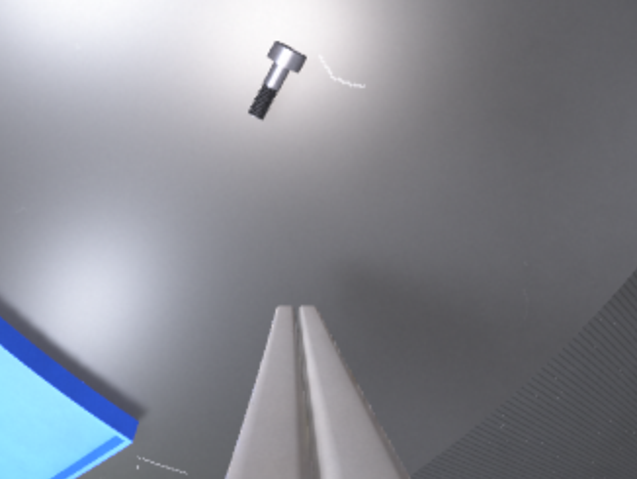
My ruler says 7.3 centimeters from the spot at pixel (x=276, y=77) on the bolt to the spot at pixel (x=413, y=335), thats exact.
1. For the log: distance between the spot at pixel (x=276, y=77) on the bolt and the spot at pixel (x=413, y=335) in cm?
7.3
